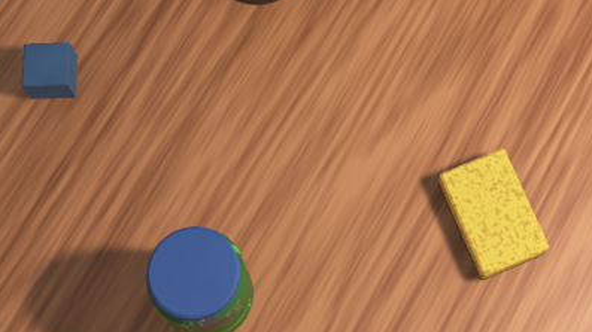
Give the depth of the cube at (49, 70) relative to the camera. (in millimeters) Approx. 1100mm
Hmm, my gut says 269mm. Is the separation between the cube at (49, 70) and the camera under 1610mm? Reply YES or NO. YES
